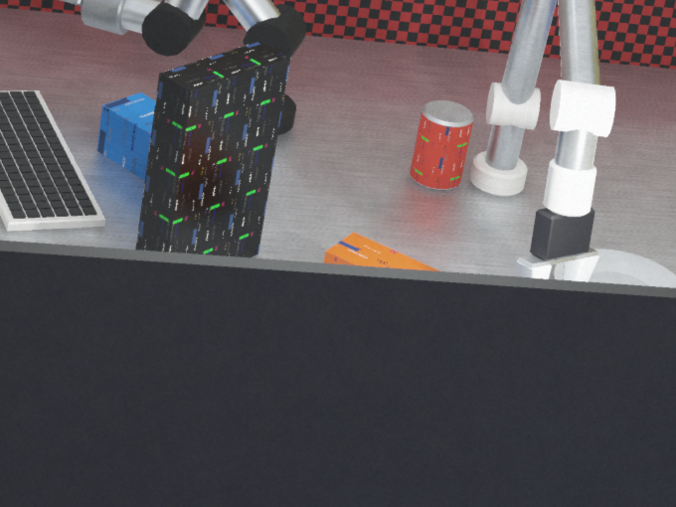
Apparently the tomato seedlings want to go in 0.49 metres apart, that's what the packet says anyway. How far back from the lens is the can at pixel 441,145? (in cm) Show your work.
Actual span ≈ 7.3 cm
Edge pixels: (415, 140), (466, 150)
Apparent span = sqrt((466 - 415)^2 + (150 - 140)^2) = 52 px
Focal length ≈ 2390 px
Depth = focal length * actual span / apparent span = 2390 * 7.3 / 52 = 335.5 cm
